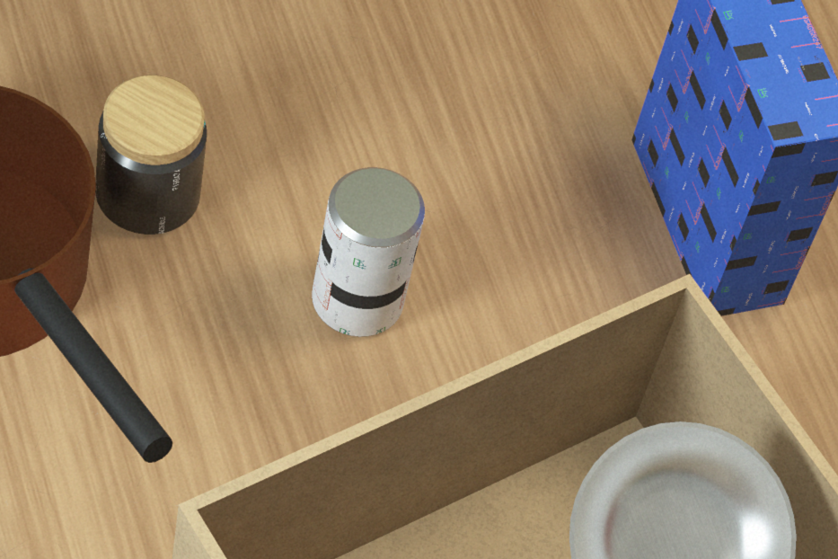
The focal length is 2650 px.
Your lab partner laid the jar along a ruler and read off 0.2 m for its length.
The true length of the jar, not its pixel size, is 0.2 m.
